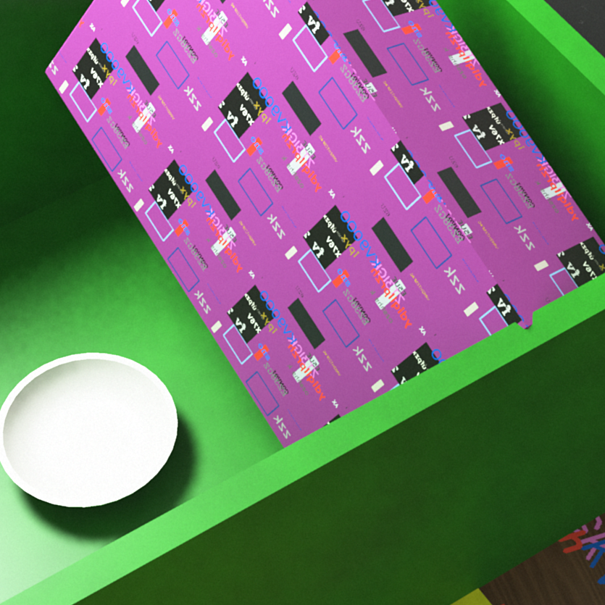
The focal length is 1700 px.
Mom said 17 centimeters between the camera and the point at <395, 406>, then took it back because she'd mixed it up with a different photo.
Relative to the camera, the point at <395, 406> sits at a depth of 57.5 centimeters.
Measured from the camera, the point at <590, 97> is 67 centimeters away.
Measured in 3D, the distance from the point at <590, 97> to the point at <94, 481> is 27.1 centimeters.
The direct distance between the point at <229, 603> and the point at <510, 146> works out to 19.8 centimeters.
